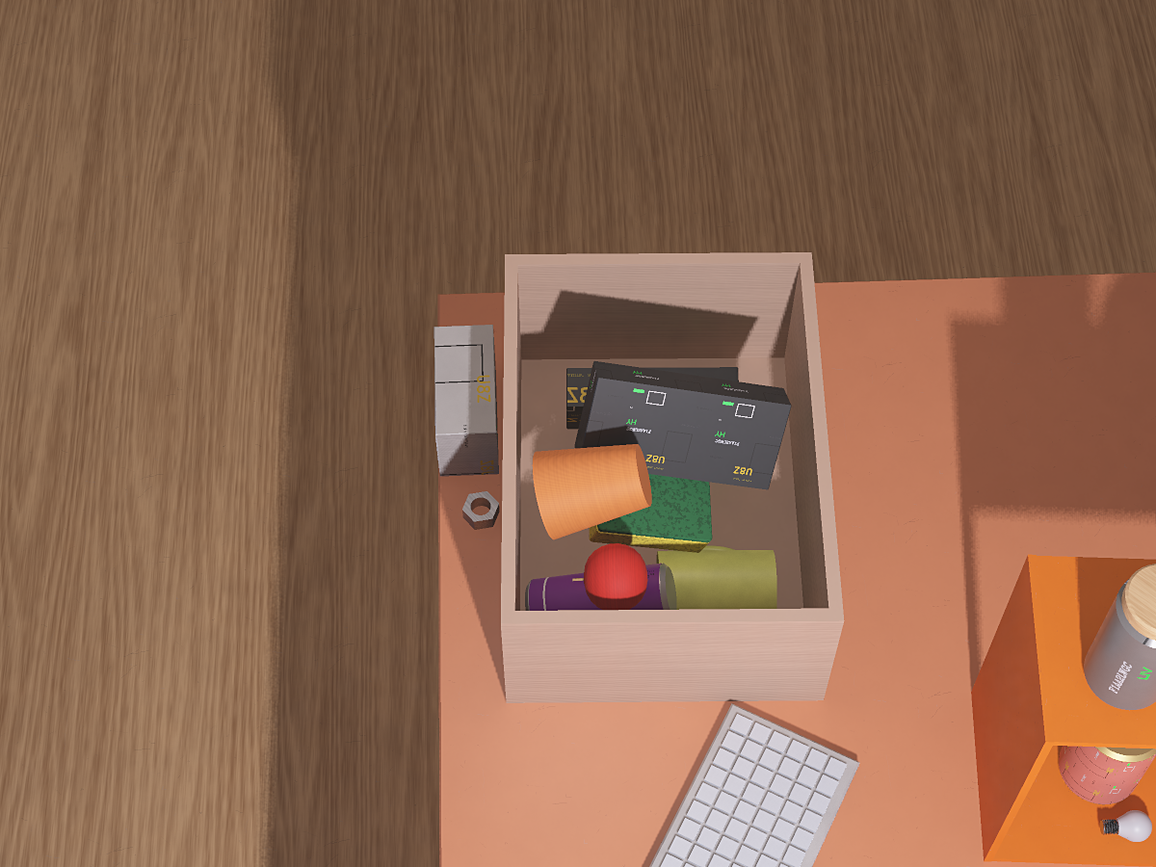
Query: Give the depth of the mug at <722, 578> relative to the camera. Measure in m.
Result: 1.87 metres
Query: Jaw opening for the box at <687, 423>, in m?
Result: 0.1 metres
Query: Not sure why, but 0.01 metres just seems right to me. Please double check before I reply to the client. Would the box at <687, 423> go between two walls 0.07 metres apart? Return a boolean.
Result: false
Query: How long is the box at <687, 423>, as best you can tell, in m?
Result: 0.19 metres
